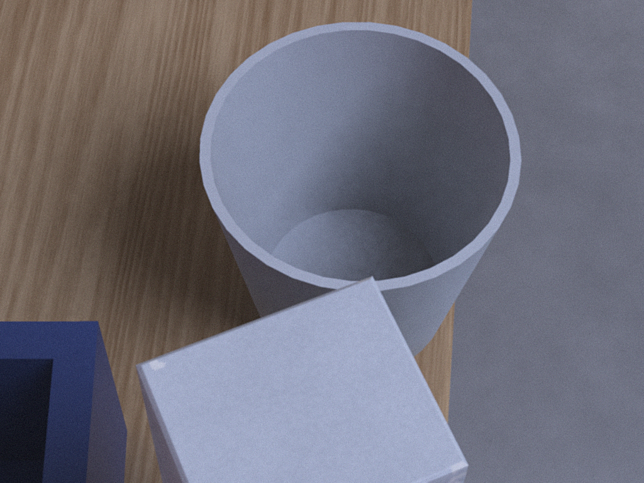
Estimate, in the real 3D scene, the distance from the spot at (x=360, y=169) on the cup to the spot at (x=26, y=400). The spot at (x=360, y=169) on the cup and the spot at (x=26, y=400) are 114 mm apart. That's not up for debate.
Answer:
114 mm
